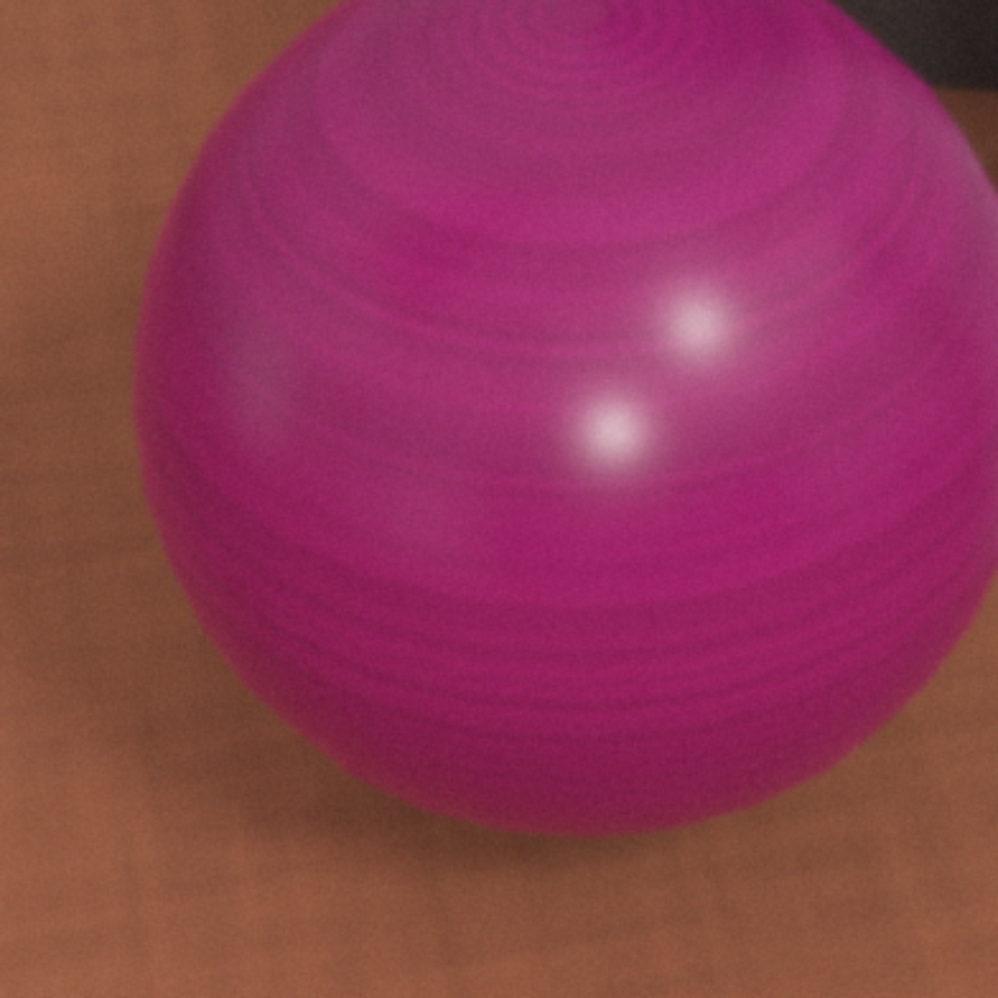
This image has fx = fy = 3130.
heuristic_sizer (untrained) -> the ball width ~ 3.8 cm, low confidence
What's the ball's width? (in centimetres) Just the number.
6.3
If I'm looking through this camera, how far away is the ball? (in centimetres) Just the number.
20
